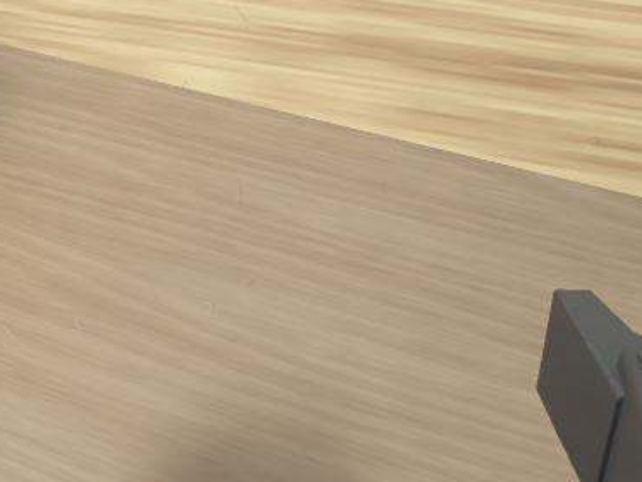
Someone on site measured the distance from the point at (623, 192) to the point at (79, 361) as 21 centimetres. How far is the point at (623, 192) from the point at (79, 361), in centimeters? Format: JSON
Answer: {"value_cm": 21}
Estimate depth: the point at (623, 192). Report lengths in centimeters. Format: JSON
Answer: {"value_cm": 28.4}
